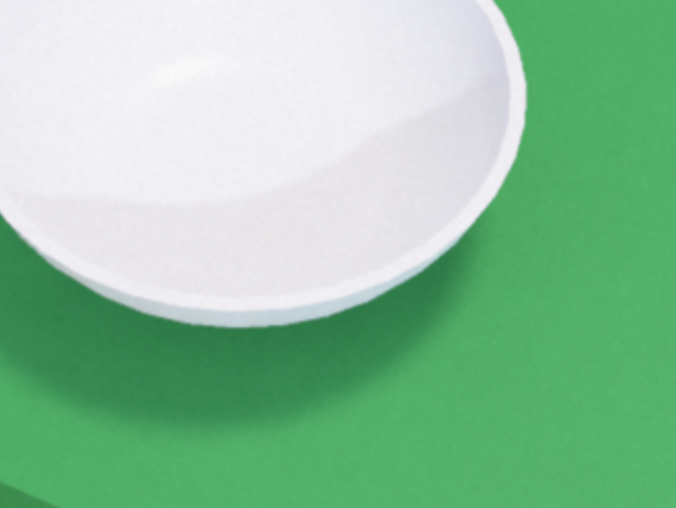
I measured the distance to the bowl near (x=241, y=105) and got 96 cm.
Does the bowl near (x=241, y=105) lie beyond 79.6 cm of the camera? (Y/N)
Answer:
Y
